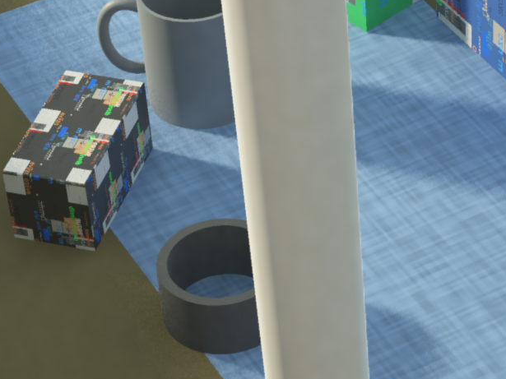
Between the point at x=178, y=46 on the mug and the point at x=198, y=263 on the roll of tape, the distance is 19 centimeters.
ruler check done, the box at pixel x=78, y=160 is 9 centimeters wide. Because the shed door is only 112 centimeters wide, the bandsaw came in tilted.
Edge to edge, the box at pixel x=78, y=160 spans 9 centimeters.
